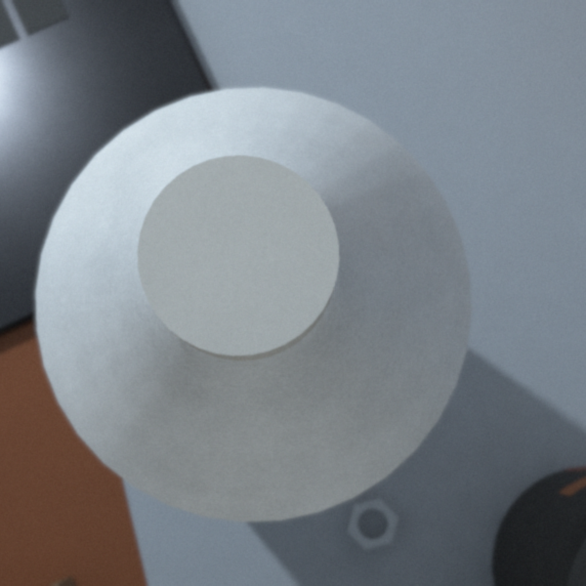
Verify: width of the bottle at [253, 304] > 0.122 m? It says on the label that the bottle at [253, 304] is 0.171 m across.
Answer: Yes
